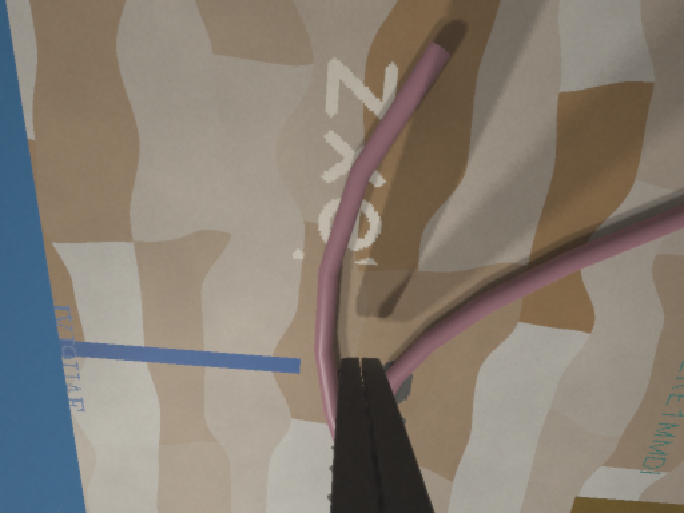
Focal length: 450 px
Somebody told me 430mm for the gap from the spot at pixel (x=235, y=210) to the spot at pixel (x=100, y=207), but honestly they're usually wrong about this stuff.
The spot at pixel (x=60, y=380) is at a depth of 164mm.
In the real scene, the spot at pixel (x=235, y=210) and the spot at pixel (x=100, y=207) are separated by 43mm, point to point.
